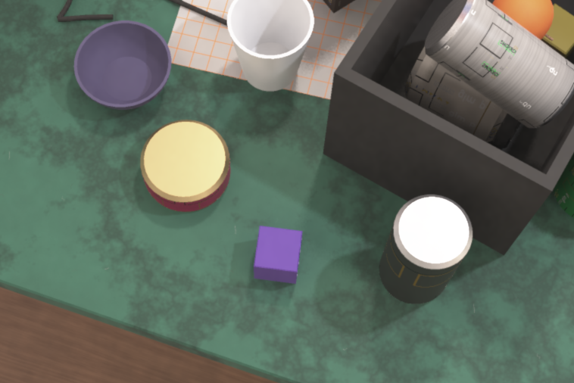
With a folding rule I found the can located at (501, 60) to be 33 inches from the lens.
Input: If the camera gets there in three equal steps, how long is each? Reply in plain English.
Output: It works out to 11 inches.
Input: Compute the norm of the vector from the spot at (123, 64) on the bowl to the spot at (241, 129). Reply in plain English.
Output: The spot at (123, 64) on the bowl and the spot at (241, 129) are 5.4 inches apart.
